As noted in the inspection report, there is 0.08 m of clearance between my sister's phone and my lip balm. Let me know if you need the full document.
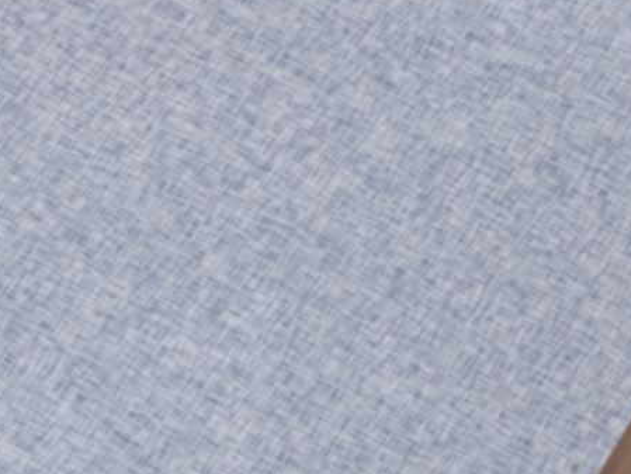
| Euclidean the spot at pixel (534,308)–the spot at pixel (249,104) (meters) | 0.31 |
